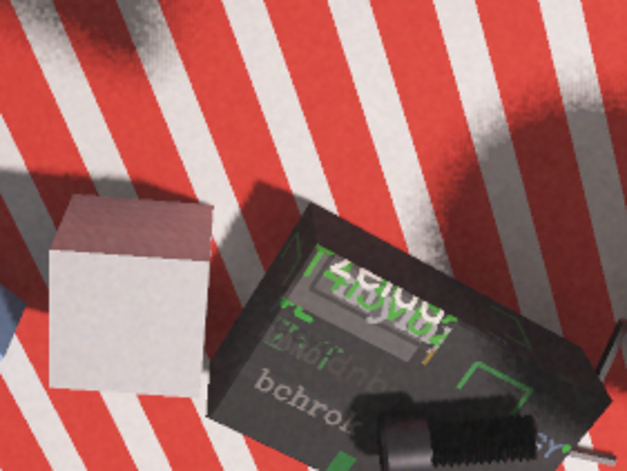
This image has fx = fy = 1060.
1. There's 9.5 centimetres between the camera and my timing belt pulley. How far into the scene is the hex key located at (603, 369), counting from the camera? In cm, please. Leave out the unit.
25.4
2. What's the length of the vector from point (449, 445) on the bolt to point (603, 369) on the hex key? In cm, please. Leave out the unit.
5.5
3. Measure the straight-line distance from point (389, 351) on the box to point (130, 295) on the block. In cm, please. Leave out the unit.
5.5
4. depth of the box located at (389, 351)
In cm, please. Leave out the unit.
22.2
